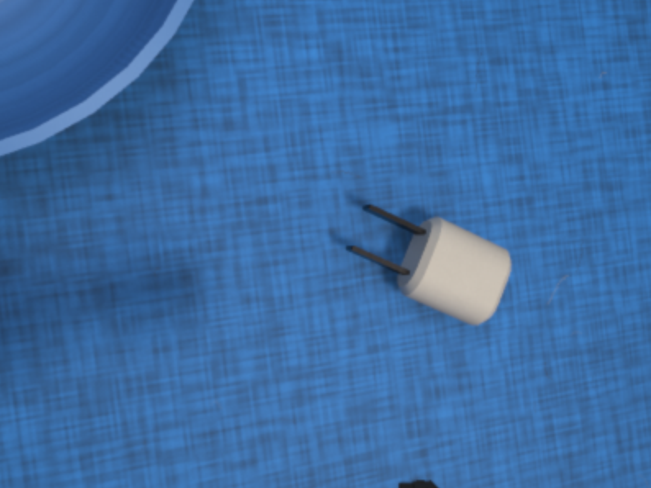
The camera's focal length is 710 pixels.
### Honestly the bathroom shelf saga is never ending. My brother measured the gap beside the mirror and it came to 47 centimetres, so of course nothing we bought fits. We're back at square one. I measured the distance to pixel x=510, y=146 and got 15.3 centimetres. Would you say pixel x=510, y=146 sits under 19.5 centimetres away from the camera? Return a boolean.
True

